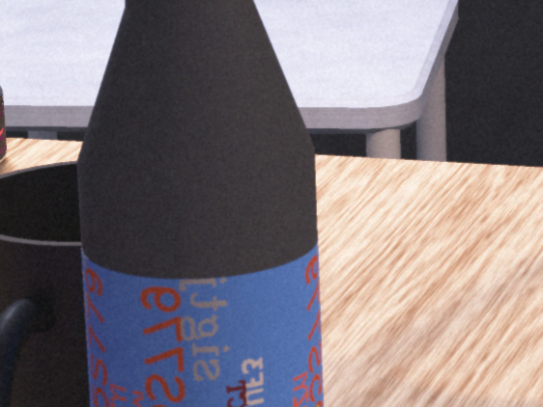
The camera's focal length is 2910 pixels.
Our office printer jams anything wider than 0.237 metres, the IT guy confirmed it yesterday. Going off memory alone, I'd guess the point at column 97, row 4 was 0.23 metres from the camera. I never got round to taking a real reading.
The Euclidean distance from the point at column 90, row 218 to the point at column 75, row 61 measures 1.802 metres.
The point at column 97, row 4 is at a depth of 2.72 metres.
